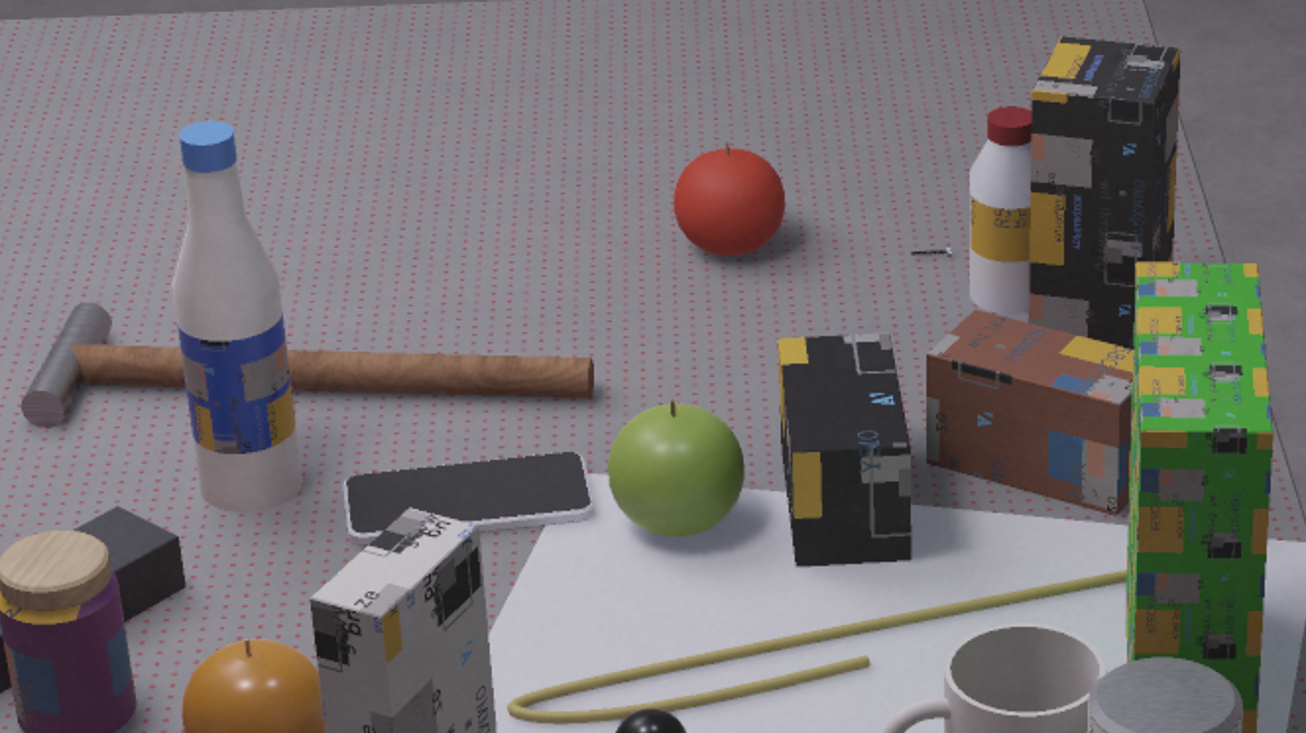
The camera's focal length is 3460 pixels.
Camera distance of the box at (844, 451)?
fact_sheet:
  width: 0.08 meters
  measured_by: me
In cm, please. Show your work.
Real size: about 8.0 cm (from the question)
Edges: (783, 453), (909, 446)
Size in the image = sqrt((909 - 783)^2 + (453 - 446)^2) = 126 px
Depth = focal length * real size / size in the image = 3460 * 8.0 / 126 = 219.7 cm
